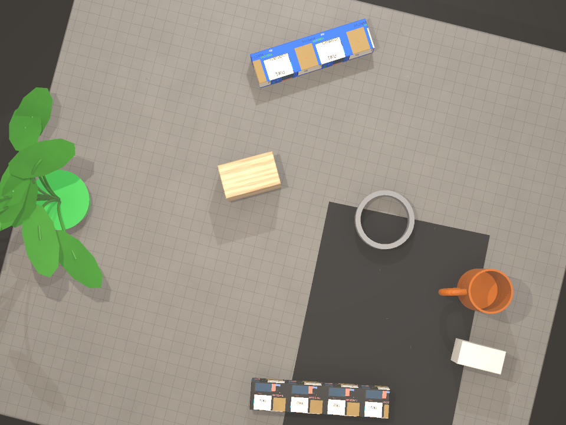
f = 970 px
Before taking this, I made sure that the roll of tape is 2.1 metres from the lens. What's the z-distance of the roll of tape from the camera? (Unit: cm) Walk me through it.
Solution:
Depth ~ 210.0 cm (your figure)
There's nothing to calculate: the depth is 210.0 cm.
